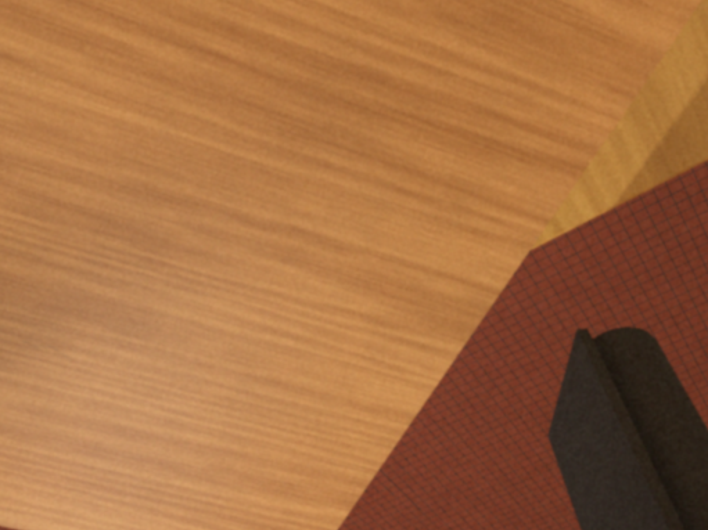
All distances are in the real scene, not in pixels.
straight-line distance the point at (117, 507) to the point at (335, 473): 4.2 centimeters
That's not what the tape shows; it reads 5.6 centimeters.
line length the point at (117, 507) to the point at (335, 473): 5.6 centimeters
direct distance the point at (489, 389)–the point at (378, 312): 163.9 centimeters
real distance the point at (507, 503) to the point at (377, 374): 196.9 centimeters
